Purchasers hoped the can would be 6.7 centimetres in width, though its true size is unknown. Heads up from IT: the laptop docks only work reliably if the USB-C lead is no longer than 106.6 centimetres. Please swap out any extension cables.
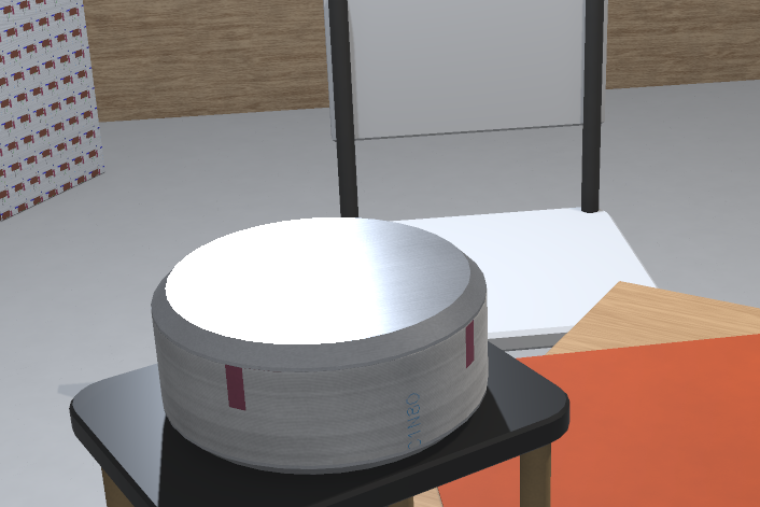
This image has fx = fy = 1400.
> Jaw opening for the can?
8.1 centimetres
